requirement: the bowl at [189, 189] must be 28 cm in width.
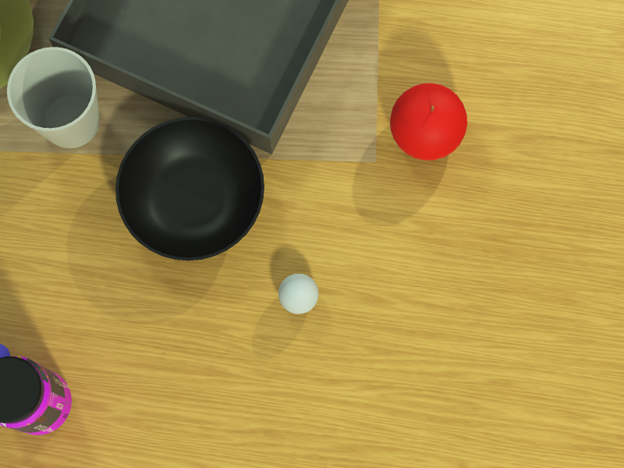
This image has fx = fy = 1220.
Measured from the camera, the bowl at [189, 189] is 124 cm away.
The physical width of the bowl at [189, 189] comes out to 15 cm.
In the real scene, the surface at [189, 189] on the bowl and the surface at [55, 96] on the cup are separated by 17 cm, point to point.
